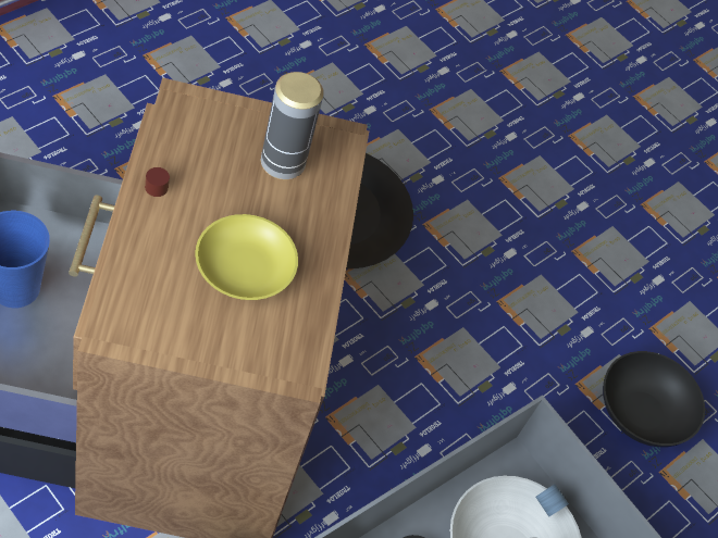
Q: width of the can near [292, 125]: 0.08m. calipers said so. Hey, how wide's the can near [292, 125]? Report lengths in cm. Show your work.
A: Real size ≈ 8.0 cm (from the question)
No estimate is needed, so the answer is 8.0 cm.
